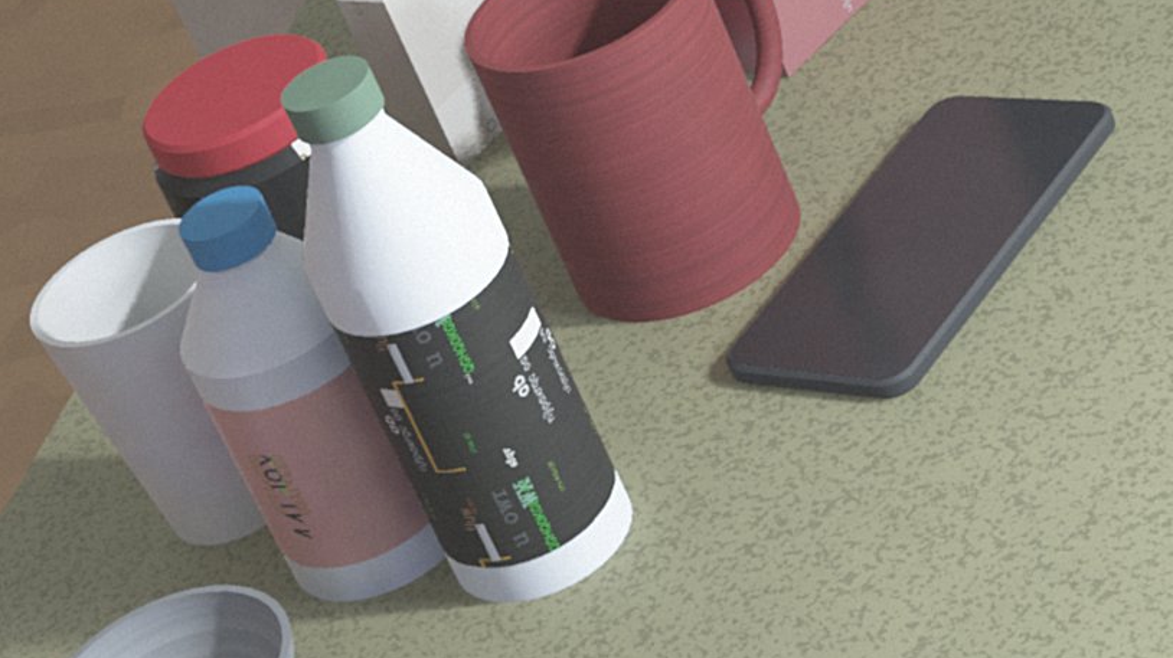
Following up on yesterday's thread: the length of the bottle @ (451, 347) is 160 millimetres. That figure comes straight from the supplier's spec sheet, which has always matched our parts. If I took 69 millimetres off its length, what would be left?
That comes to 91 millimetres.
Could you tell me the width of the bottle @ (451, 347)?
51 millimetres
